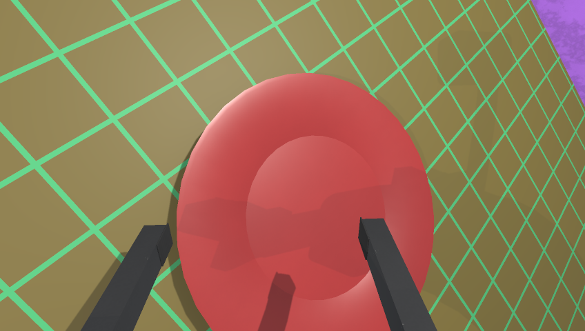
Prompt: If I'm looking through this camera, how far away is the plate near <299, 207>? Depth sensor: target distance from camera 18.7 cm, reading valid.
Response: 18.7 cm.

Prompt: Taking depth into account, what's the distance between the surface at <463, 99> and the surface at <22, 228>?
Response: Approximately 29.9 cm.

